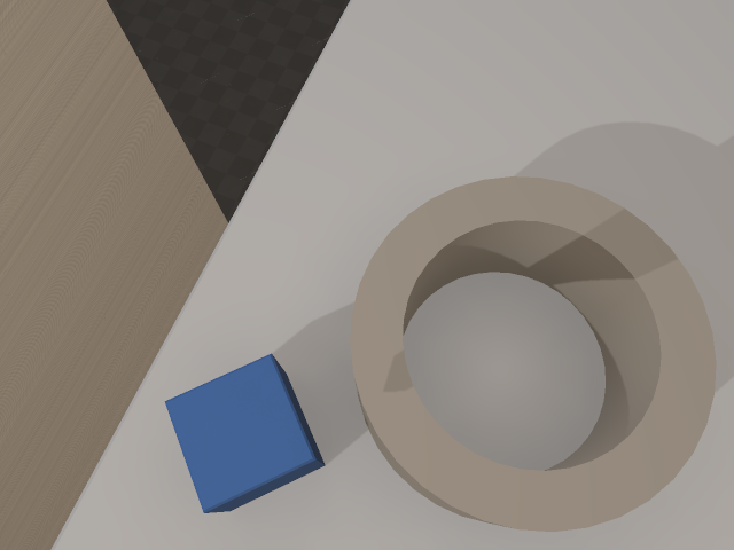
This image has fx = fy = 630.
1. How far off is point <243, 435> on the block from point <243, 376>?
roughly 0.018 m
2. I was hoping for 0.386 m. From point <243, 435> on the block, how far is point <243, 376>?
roughly 0.018 m
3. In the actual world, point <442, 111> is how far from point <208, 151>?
roughly 0.965 m
